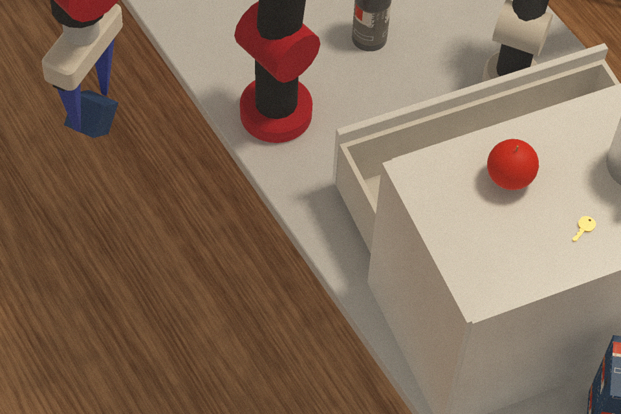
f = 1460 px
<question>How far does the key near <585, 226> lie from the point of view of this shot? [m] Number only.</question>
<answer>1.9</answer>
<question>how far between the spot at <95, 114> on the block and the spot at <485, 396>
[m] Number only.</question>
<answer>0.66</answer>
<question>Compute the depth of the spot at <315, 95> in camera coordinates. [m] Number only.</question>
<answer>2.4</answer>
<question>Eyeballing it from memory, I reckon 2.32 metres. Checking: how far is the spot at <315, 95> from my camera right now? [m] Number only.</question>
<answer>2.4</answer>
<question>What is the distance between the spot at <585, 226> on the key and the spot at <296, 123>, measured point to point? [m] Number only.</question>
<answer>0.59</answer>
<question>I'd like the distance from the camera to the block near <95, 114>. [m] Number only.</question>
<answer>1.97</answer>
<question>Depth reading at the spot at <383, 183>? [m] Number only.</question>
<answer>1.97</answer>
